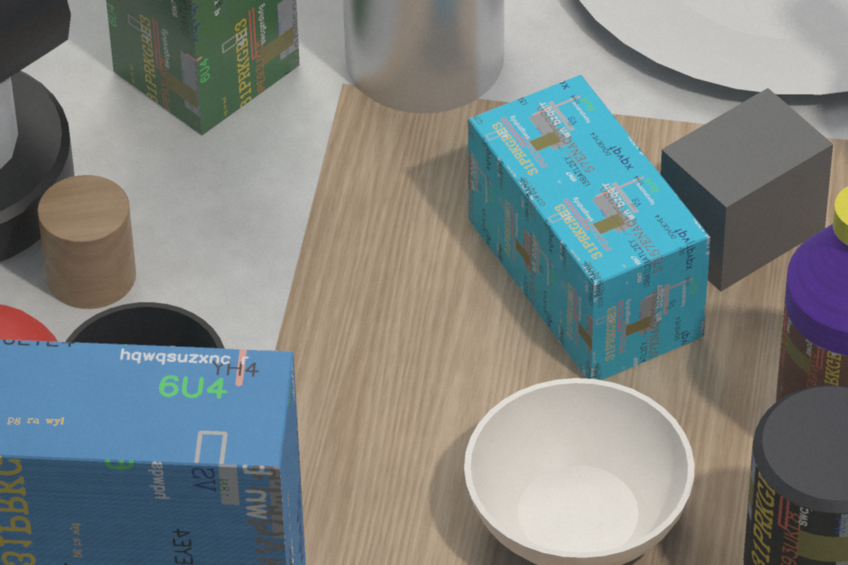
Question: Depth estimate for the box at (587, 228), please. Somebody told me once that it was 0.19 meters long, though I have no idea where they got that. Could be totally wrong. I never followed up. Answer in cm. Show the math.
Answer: Real span ≈ 14.8 cm
Edges: (499, 106), (677, 347)
Span in pixels = √((677 - 499)² + (347 - 106)²) = 300 px
Focal length ≈ 3860 px
Distance from the camera = focal length · real span / span in pixels = 3860 · 14.8 / 300 = 190.4 cm
